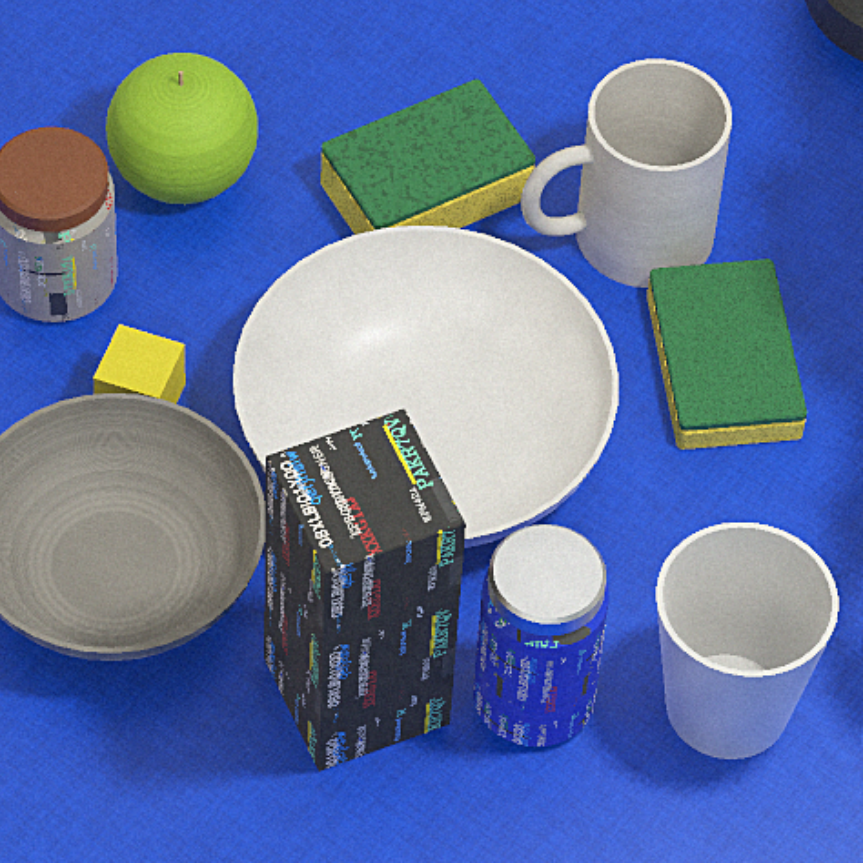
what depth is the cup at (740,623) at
6.8 ft
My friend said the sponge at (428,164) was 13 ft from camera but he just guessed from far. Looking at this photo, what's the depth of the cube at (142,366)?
7.1 ft
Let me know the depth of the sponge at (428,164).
7.4 ft
